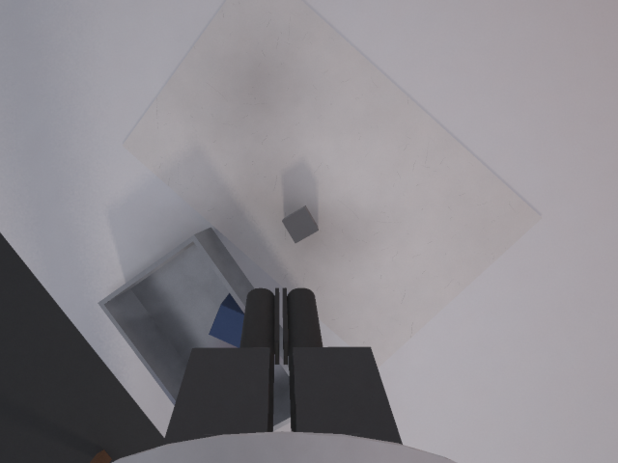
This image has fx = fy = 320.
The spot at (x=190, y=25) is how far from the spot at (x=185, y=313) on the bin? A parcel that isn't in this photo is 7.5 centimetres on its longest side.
around 32.3 centimetres
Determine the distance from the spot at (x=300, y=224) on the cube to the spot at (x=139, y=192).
around 19.6 centimetres
